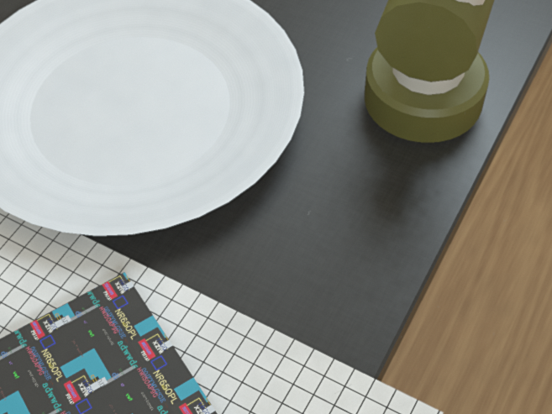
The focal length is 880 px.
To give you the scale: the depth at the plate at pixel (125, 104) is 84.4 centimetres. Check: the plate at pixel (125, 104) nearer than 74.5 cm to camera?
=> No.
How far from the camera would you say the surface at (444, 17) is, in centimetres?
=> 69.8 cm.
